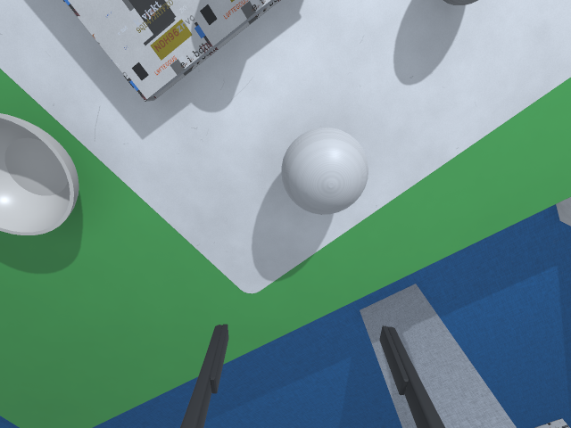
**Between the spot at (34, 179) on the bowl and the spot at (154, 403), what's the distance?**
approx. 179.5 centimetres

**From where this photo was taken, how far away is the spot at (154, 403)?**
approx. 161 centimetres

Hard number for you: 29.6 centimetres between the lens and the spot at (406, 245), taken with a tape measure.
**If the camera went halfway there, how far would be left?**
14.8 centimetres

